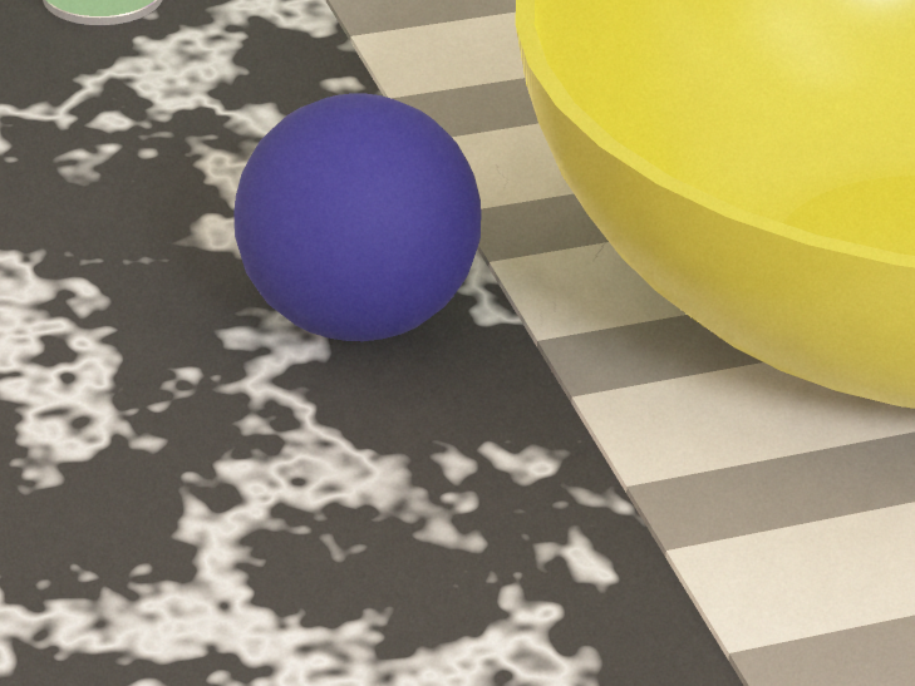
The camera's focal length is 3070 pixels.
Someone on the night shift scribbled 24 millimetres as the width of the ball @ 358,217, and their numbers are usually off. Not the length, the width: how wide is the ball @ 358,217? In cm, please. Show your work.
Distance ≈ 48.5 cm
Endpoints: (235, 216), (480, 216)
Size in the image = 480 - 235 = 245 px
Real size = distance * size in the image / focal length = 48.5 * 245 / 3070 = 3.9 cm
